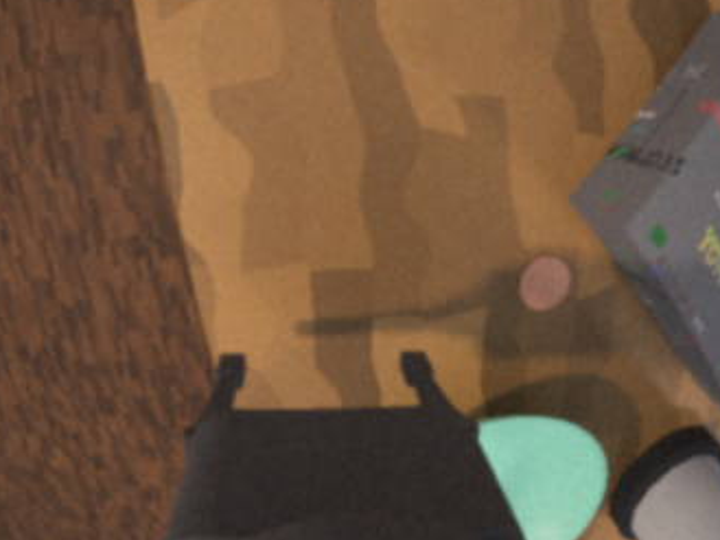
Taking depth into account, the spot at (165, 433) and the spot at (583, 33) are 1068mm apart.
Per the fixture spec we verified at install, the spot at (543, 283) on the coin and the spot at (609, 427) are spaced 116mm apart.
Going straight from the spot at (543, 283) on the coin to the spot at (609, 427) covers 116mm.
